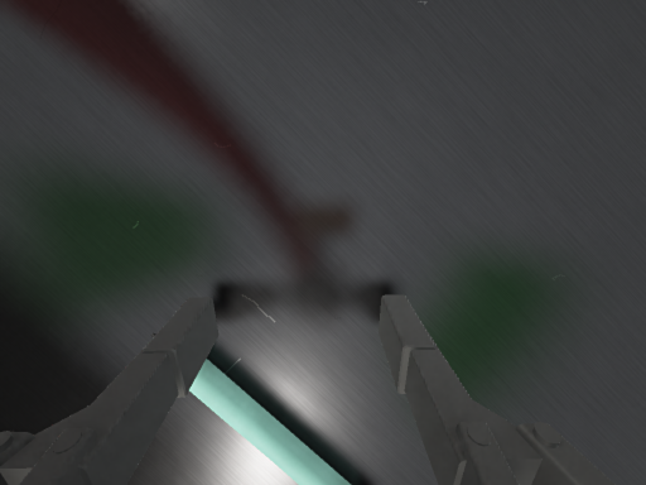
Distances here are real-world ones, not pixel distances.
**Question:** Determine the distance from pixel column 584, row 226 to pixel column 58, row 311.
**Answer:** ~0.257 m

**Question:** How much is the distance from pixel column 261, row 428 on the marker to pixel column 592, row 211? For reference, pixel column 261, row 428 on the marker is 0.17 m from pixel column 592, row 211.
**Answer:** 0.17 m

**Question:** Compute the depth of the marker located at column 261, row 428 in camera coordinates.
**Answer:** ~0.11 m

